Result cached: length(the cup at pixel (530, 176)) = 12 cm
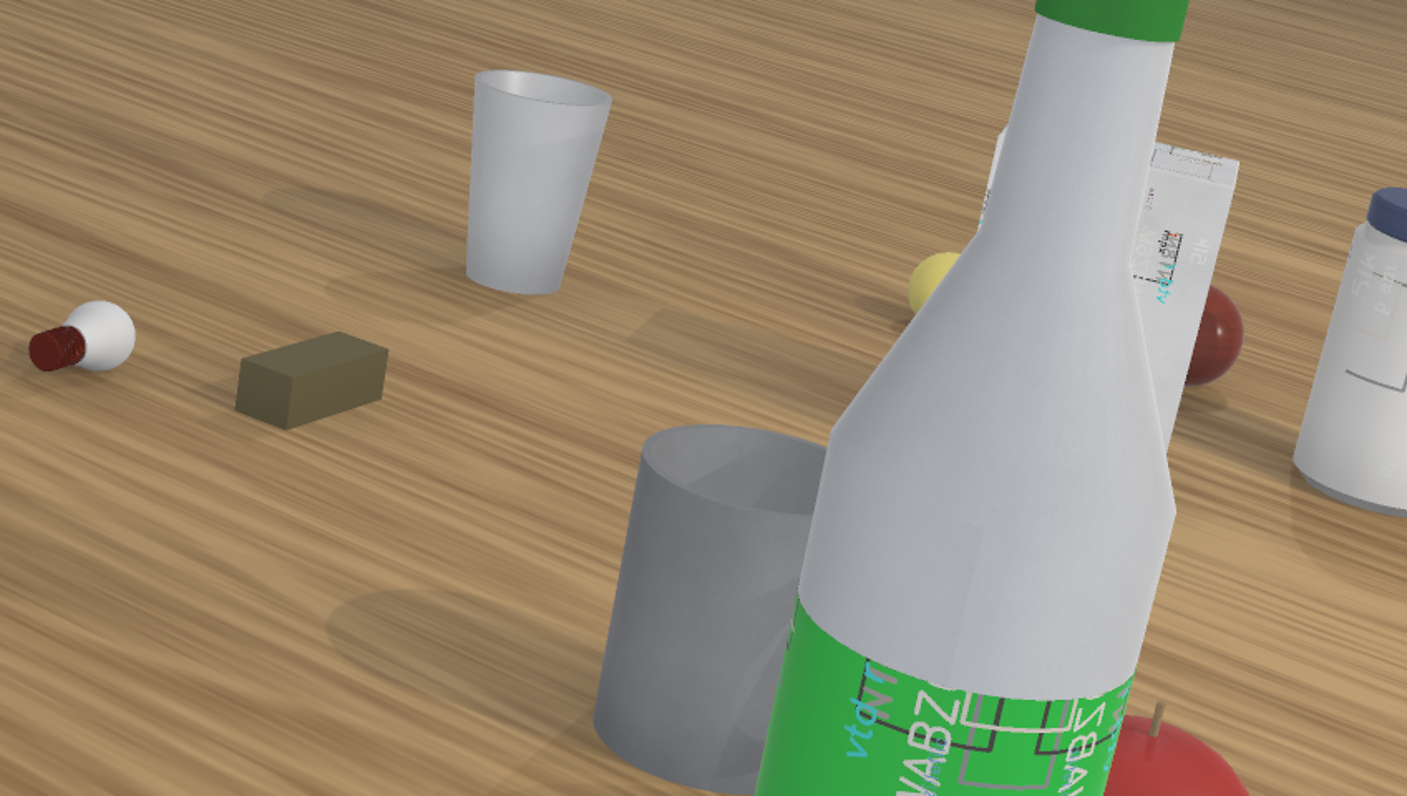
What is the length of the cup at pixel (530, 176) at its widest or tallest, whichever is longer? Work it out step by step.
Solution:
Physical size = 12.0 cm (as stated)
There's nothing to calculate: the length is 12.0 cm.
